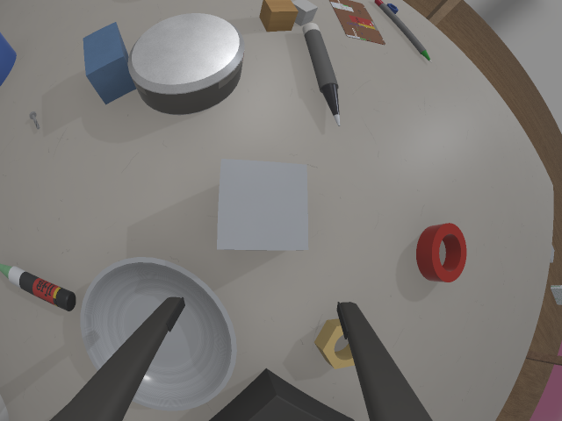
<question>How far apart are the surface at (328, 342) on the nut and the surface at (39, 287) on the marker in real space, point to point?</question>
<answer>203 mm</answer>
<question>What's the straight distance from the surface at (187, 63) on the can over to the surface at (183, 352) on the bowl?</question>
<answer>It comes to 185 mm.</answer>
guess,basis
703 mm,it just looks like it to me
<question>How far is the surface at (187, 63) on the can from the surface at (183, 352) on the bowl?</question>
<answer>Roughly 185 mm.</answer>
